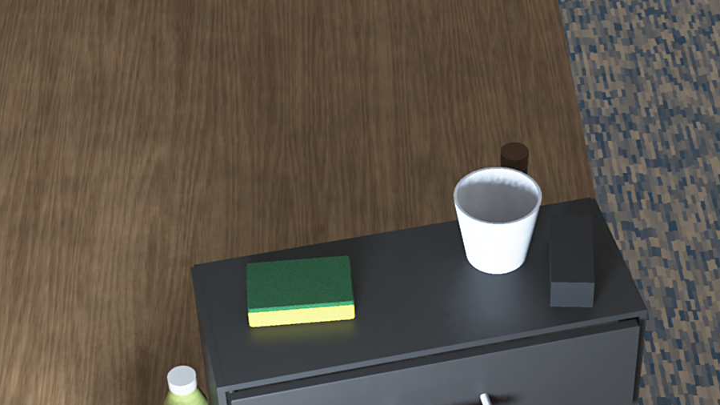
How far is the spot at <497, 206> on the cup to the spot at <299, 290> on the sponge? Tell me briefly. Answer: It comes to 0.23 metres.
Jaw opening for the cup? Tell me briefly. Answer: Close to 0.08 metres.
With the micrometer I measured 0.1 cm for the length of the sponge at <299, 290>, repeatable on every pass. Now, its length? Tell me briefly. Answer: I think there's been a mix-up: it looks like 0.1 metres, not 0.1 cm.
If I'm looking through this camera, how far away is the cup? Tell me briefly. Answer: I'd say 1.87 metres.
